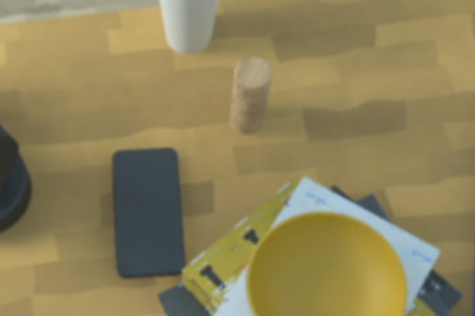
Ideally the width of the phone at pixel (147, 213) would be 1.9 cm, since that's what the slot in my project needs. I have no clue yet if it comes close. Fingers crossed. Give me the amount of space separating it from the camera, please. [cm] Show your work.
True size ≈ 6.7 cm
Endpoints: (114, 214), (180, 211)
Size in pixels = √((180 − 114)² + (214 − 211)²) = 66 px
Focal length ≈ 840 px
Depth = focal length × true size / size in pixels = 840 × 6.7 / 66 = 85.3 cm
